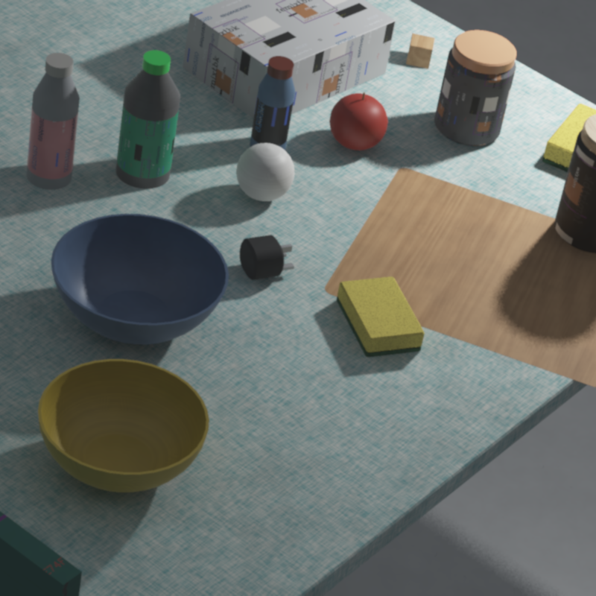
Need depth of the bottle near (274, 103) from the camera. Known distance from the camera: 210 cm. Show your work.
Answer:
Depth = 210.0 cm (your figure)
So the depth is 210.0 cm.
